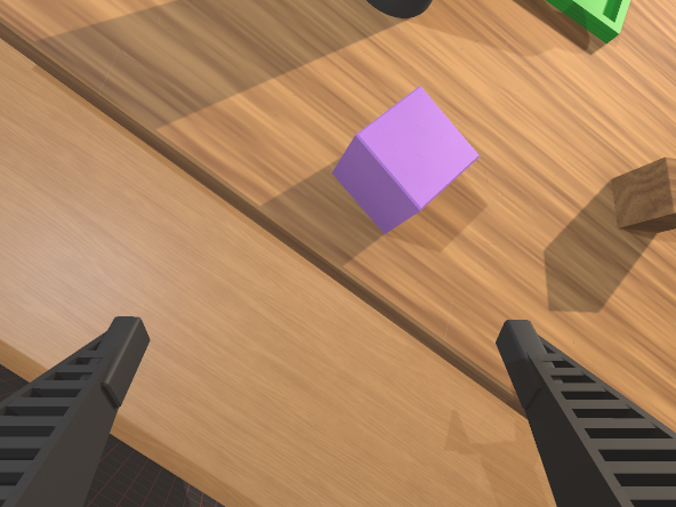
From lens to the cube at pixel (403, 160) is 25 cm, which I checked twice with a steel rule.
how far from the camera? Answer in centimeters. 25 cm.
